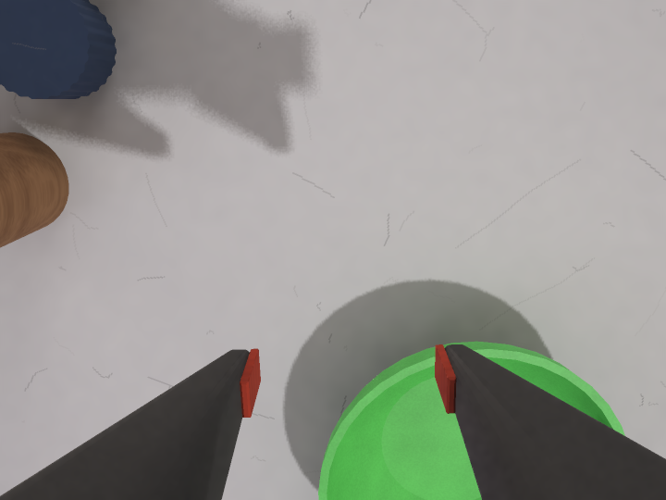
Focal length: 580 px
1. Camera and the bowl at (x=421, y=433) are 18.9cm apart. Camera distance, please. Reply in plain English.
That's 18.9cm.
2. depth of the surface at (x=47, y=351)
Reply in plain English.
The camera is 18.3cm from the surface at (x=47, y=351).
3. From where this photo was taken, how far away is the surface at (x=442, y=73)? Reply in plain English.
That's 16.4cm.
